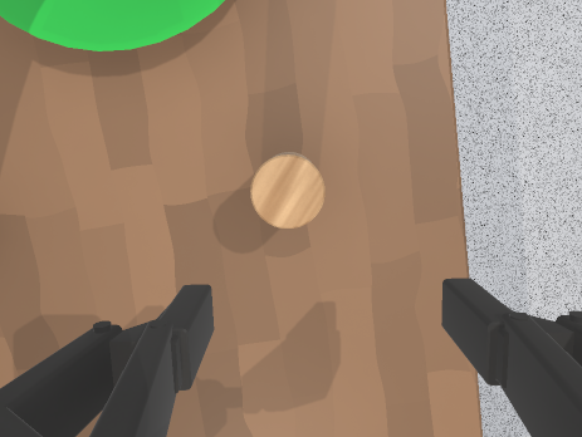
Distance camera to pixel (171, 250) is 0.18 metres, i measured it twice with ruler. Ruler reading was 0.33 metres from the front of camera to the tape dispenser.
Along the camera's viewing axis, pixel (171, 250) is 0.18 metres out.
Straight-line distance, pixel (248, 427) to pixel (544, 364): 0.152 metres.
